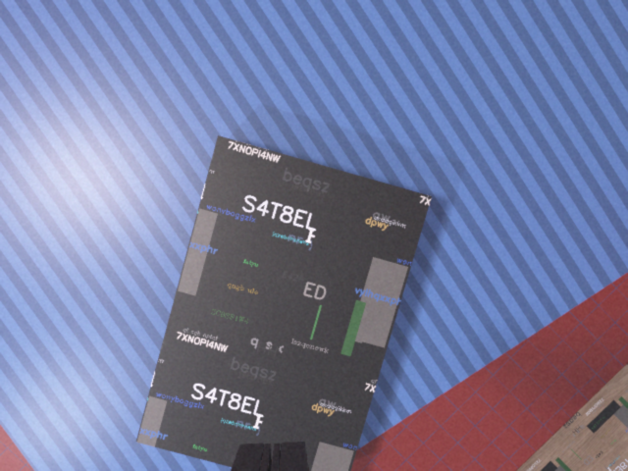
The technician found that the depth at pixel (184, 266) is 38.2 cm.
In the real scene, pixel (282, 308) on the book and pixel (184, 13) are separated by 23.9 cm, point to point.
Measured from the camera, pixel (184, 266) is 38.2 cm away.
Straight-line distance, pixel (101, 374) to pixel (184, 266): 12.6 cm.
